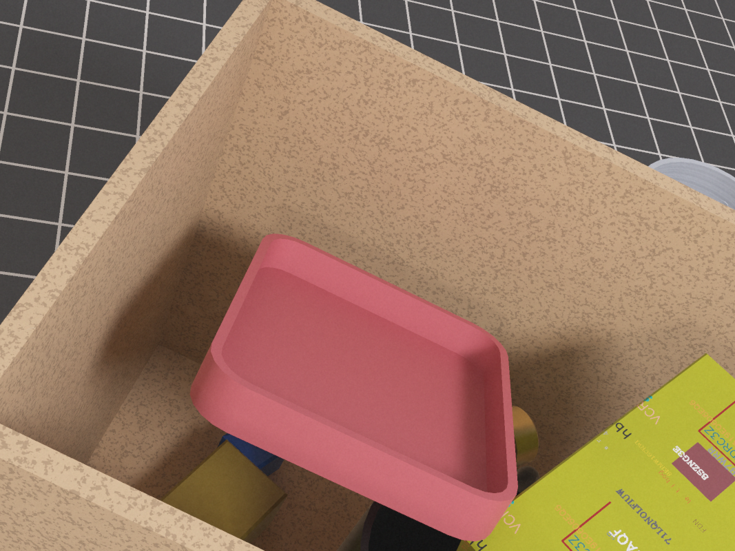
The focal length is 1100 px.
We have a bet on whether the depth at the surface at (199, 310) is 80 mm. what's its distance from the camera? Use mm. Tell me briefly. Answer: The surface at (199, 310) sits 504 mm from the camera.
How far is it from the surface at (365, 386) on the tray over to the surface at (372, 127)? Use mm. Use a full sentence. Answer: The segment joining the surface at (365, 386) on the tray and the surface at (372, 127) has a length of 99 mm.
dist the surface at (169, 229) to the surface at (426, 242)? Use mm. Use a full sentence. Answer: The surface at (169, 229) and the surface at (426, 242) are 100 mm apart.
